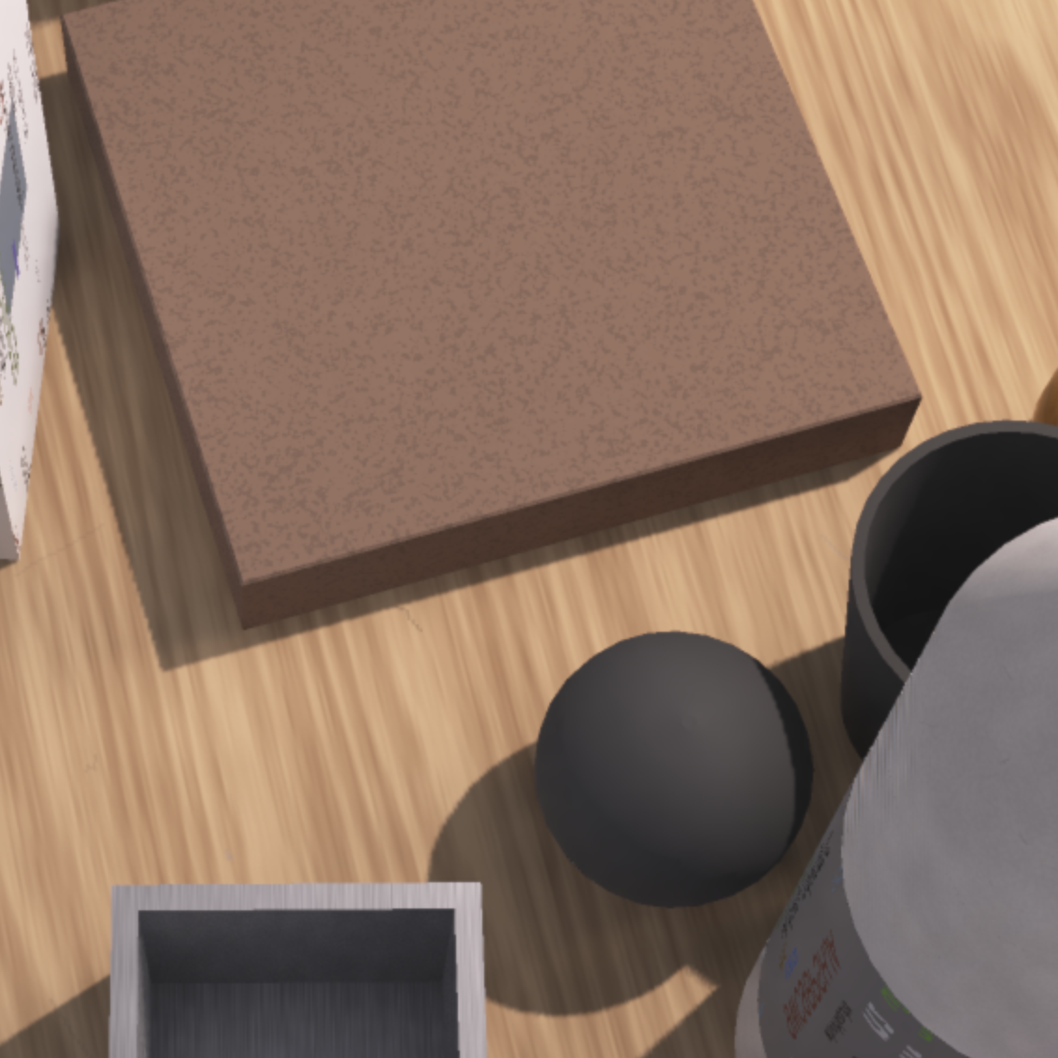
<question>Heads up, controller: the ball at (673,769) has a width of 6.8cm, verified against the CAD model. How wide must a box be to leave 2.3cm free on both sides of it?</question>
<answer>11.4cm</answer>
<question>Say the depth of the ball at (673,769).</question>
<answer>72cm</answer>
